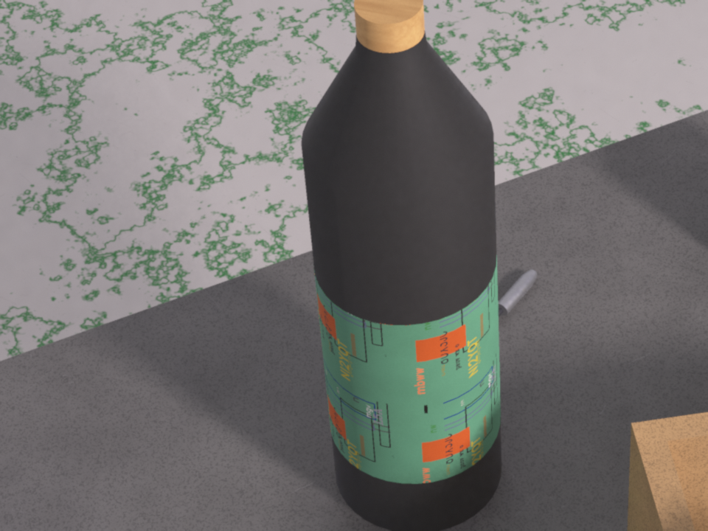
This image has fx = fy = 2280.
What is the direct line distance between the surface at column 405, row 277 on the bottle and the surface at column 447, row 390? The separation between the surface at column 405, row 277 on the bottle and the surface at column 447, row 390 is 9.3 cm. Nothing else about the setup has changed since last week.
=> 9.3 cm
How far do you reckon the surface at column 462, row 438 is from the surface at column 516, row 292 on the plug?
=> It comes to 18.8 cm.
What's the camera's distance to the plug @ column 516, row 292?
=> The camera is 142.4 cm from the plug @ column 516, row 292.
